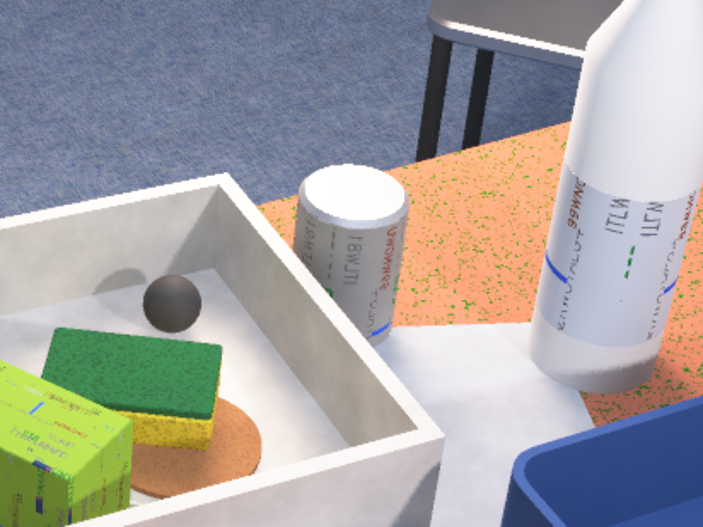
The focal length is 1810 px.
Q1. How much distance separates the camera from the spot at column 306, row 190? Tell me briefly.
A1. Somewhere near 47 in.

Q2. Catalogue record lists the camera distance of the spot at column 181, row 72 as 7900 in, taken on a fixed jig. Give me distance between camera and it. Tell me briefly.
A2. It looks closer to 125.3 in, so I'd double-check that 7900 in.

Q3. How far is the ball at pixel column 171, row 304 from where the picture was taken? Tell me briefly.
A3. Looks like 47.4 in.

